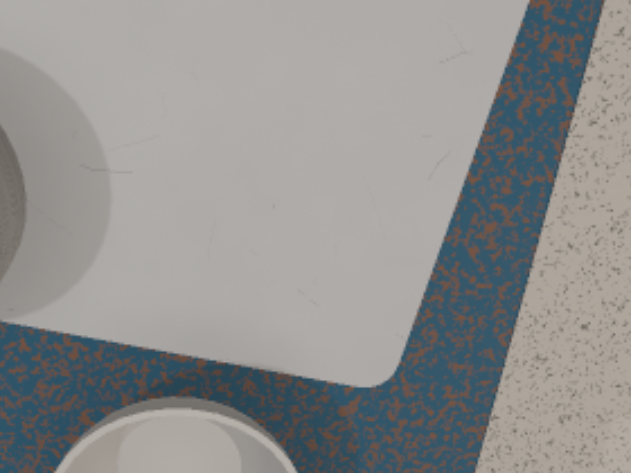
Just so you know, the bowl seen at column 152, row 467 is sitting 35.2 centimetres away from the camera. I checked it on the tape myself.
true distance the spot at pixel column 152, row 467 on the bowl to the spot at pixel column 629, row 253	94.5 centimetres.
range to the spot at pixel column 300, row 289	33.5 centimetres.
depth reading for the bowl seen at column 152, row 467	35.2 centimetres.
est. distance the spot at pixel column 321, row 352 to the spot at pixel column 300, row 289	3.2 centimetres.
